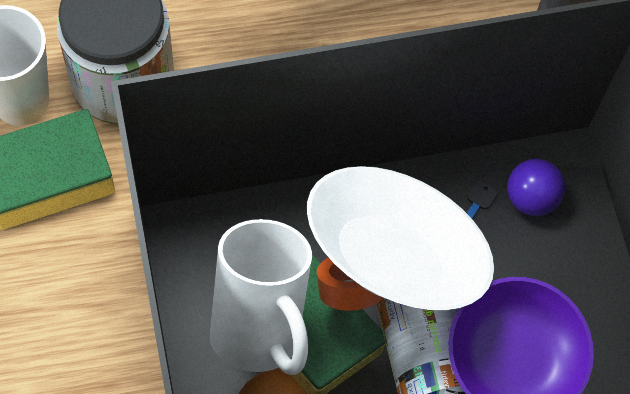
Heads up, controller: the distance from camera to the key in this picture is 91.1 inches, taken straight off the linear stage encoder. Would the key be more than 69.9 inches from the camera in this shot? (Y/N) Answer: Y
